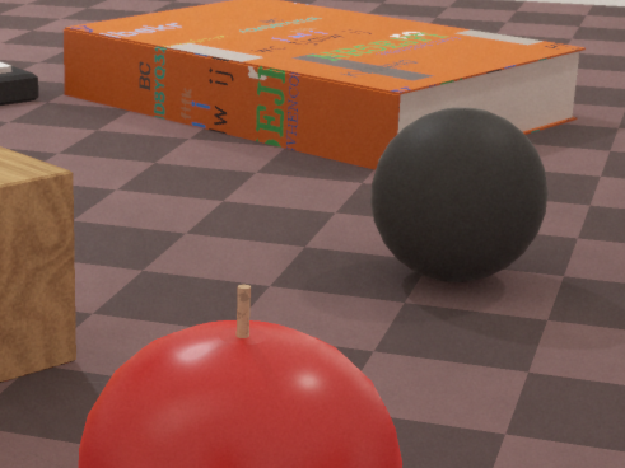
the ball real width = 0.05 m.
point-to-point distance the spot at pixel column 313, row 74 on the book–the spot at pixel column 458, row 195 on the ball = 0.2 m.
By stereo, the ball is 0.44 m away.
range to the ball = 0.44 m.
